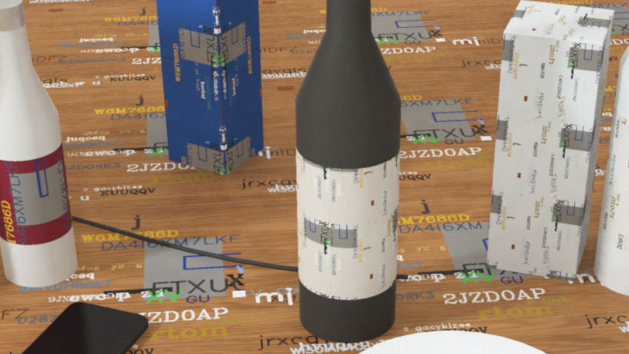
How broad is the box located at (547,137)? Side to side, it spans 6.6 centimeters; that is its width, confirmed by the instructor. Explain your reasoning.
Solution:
Actual span = 6.6 cm (your figure)
Answer: 6.6 cm
